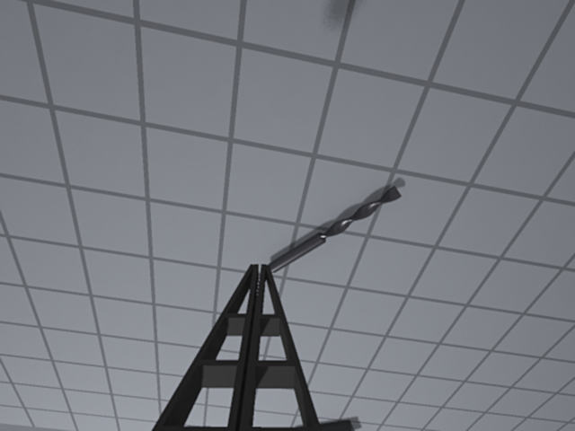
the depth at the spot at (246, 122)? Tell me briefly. The range from the camera to the spot at (246, 122) is 16.6 centimetres.
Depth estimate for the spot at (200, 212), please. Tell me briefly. The camera sees the spot at (200, 212) at a depth of 19.6 centimetres.
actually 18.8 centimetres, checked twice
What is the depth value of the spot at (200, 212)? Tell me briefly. The camera sees the spot at (200, 212) at a depth of 18.8 centimetres.
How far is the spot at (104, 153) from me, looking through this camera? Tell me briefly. The z-distance from the camera to the spot at (104, 153) is 16.9 centimetres.
